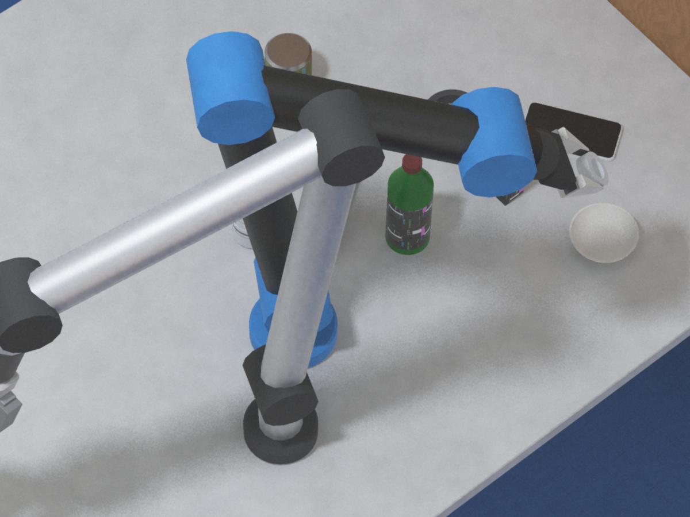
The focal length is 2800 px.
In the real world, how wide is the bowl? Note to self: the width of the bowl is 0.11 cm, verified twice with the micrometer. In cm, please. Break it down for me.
0.11 cm can't be right, so I'll go by the picture.
Depth ≈ 431.2 cm
Edges: (569, 232), (638, 232)
Span in pixels = 638 − 569 = 69 px
Real span = depth × span in pixels / focal length = 431.2 × 69 / 2800 = 10.6 cm
